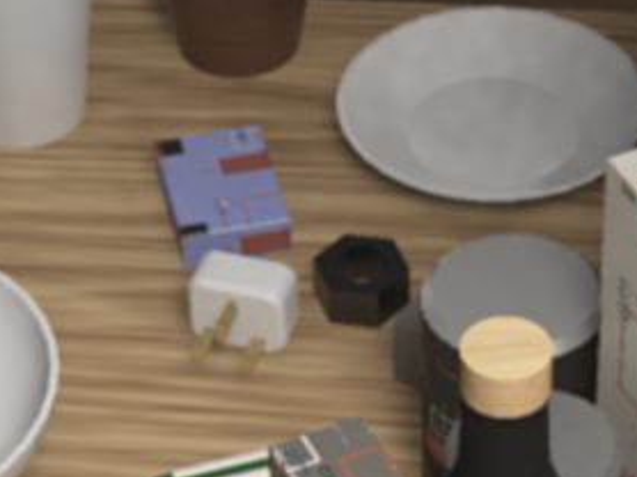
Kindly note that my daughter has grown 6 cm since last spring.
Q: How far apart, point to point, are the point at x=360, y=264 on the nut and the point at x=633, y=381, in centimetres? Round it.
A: 25 cm
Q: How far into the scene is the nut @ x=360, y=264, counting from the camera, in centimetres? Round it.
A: 133 cm
